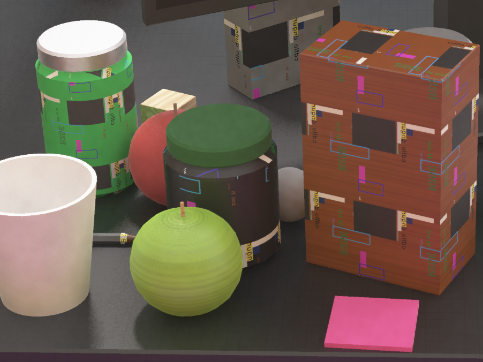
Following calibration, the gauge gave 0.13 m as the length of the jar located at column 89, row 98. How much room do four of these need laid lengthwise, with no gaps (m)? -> Going by the figure you gave, it's 0.52 m.
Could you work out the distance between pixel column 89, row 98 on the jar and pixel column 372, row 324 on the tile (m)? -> 0.276 m
